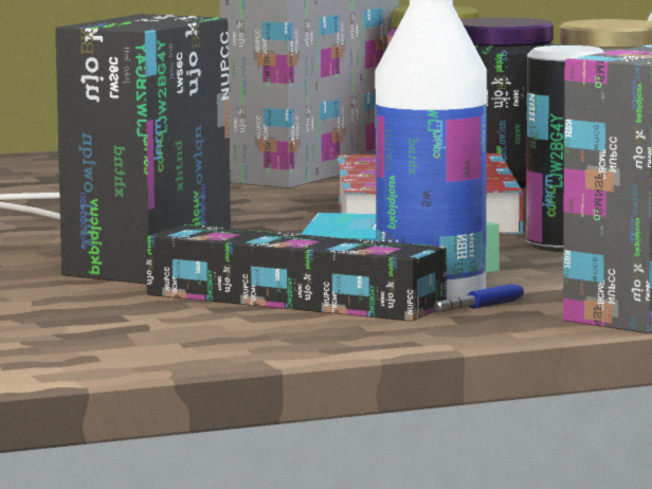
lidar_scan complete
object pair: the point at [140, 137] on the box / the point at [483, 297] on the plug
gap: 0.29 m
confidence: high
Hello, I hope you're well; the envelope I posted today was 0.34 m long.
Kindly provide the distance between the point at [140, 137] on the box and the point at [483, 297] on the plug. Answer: 0.29 m.
